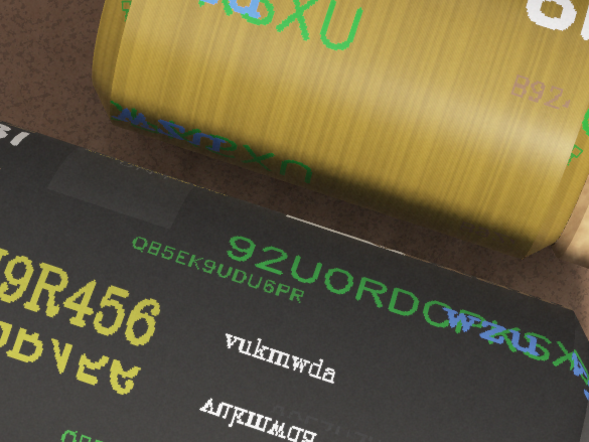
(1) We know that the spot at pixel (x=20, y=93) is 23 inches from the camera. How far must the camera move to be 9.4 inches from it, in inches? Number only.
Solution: 13.6
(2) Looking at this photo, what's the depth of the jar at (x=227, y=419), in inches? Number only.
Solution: 17.8
